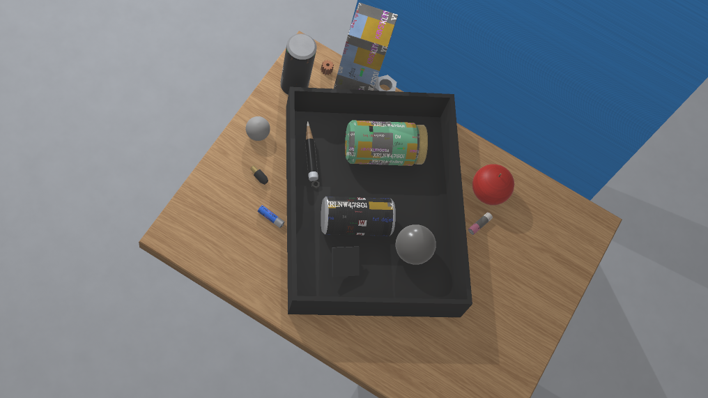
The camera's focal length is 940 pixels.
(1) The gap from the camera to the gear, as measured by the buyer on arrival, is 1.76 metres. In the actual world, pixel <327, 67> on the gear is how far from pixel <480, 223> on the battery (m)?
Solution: 0.41 m
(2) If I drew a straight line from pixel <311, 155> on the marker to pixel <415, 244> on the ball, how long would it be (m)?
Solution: 0.25 m
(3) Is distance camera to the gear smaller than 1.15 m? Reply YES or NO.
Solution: NO
